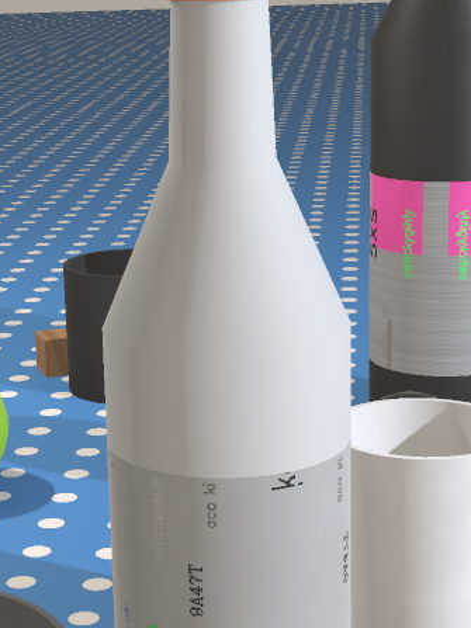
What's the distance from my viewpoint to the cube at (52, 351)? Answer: 106.7 centimetres.
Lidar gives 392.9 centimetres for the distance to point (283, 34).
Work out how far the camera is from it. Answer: 392.9 centimetres.
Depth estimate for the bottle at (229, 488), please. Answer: 44.9 centimetres.
